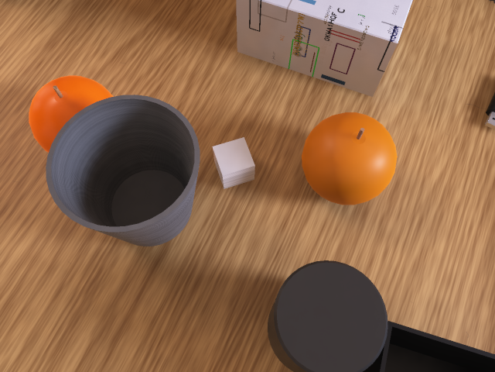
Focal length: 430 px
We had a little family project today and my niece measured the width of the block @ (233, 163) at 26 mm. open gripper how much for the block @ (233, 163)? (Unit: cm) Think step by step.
Physical span ≈ 2.6 cm (given)
There's nothing to calculate: the width is 2.6 cm.
